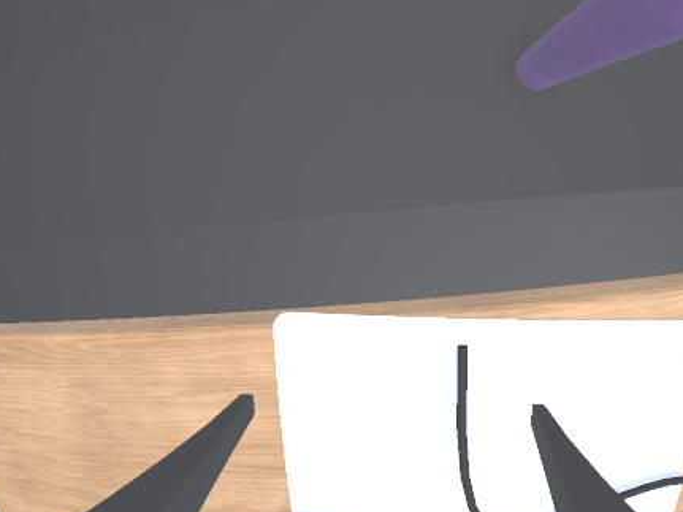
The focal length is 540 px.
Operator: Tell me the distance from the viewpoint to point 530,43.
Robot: approximately 1.049 metres
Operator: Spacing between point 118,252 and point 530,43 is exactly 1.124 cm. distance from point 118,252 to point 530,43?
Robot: 1.124 cm can't be right. It looks like about 1.124 metres.
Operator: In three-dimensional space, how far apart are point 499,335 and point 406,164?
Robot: approximately 0.898 metres
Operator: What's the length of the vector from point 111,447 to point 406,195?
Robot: approximately 0.91 metres
